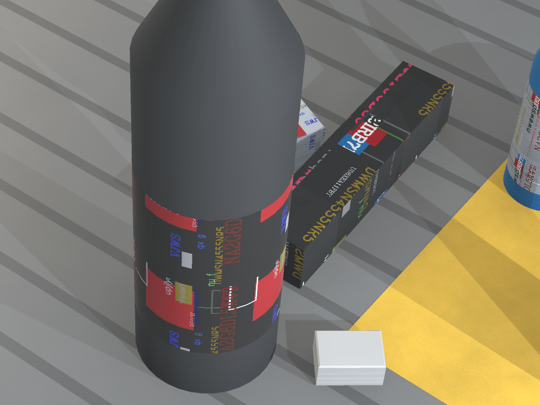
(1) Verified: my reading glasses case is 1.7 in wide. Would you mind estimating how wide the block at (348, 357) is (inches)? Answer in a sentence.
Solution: It's about 1.7 in across.
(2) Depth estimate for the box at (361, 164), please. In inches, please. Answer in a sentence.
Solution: The camera is 36.3 in from the box at (361, 164).
